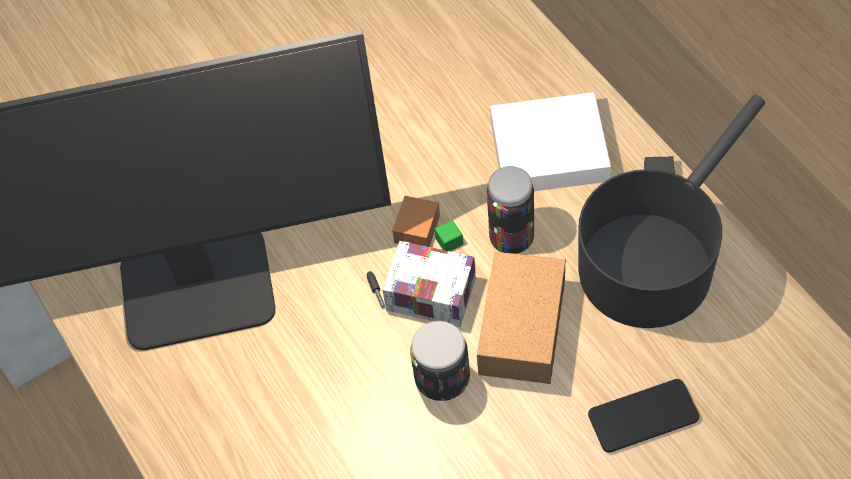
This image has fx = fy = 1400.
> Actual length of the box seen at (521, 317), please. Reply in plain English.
Probably 0.6 feet.
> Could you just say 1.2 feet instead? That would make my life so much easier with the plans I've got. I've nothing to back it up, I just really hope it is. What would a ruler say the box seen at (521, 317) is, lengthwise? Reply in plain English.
Probably 0.6 feet.
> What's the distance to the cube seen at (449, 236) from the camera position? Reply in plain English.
Maybe 6.8 feet.
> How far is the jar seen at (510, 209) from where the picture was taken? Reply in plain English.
About 6.5 feet from the camera.
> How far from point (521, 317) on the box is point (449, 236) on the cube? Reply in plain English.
I'd say 0.6 feet.
